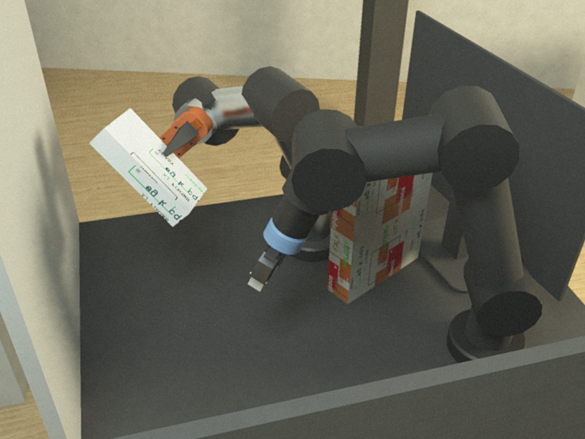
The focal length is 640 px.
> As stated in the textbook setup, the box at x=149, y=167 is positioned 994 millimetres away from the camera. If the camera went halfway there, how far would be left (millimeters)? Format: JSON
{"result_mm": 497}
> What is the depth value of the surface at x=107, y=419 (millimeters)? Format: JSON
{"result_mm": 999}
